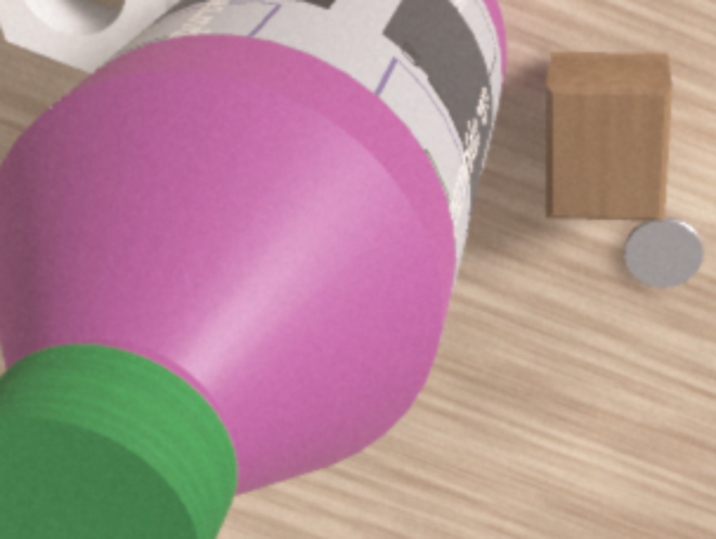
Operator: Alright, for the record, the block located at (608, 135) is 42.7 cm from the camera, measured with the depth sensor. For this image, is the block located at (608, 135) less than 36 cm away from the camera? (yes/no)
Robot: No
